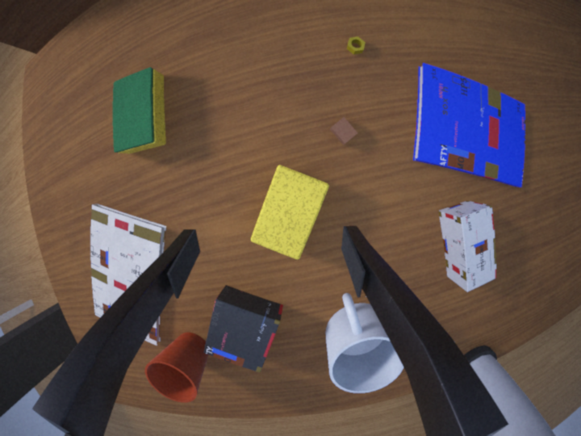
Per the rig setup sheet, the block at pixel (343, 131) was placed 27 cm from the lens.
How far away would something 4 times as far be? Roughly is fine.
108 cm
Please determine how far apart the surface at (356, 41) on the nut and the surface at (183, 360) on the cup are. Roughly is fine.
45 cm
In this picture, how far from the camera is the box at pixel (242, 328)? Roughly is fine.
28 cm
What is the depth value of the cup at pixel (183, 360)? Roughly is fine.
27 cm
